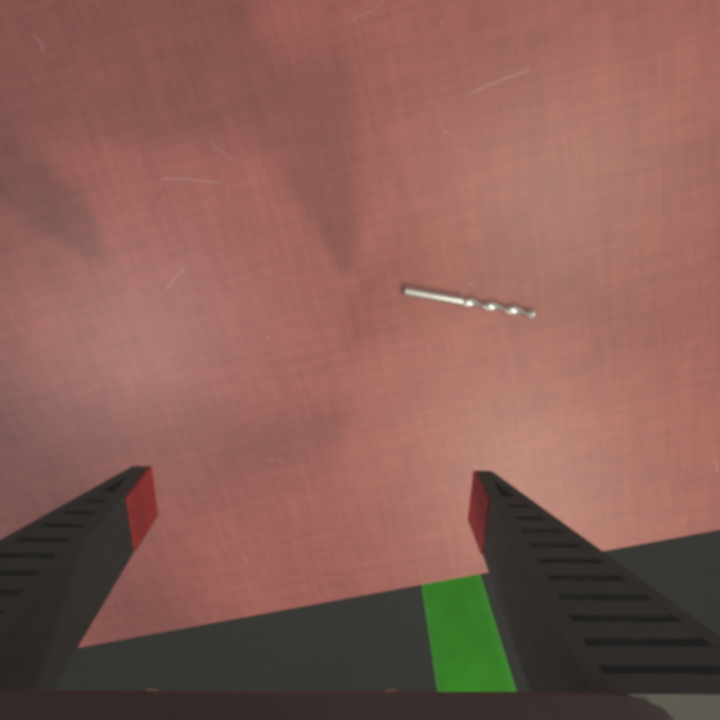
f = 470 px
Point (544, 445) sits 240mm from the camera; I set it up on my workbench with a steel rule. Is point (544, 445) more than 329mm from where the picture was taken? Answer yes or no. no
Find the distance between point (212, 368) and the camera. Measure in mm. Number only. 228
